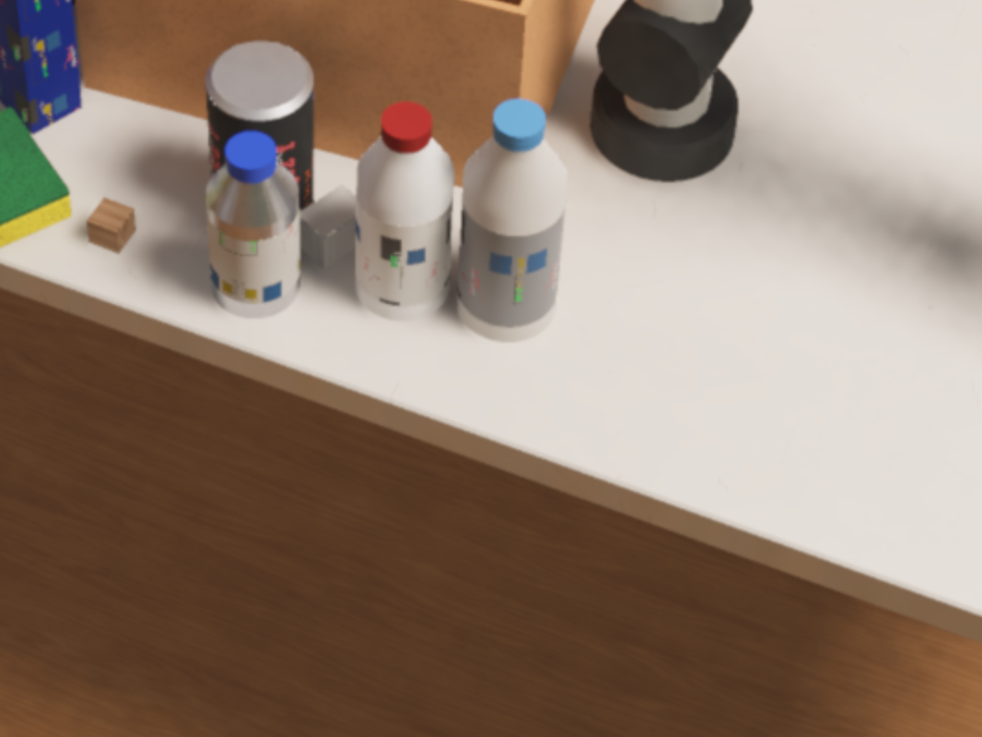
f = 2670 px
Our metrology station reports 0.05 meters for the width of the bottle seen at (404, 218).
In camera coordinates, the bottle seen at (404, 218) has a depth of 1.38 meters.
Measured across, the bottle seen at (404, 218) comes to 0.05 meters.
